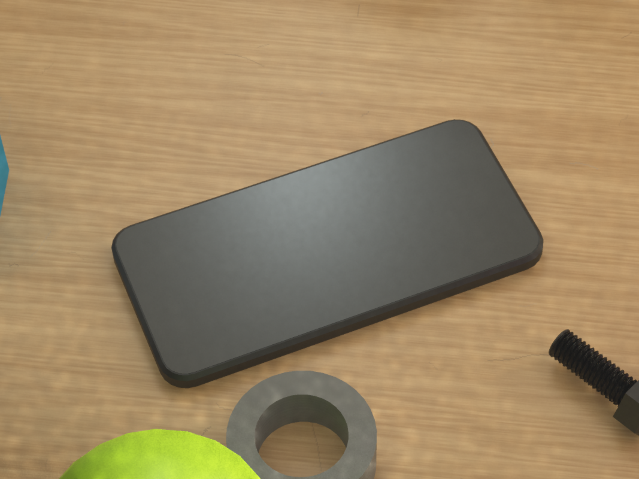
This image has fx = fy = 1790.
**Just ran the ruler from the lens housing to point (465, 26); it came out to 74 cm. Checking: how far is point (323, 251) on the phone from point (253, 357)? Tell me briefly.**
5.2 cm

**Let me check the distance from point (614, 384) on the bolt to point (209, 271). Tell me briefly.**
It comes to 15.3 cm.

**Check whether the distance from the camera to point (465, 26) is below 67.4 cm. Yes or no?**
No

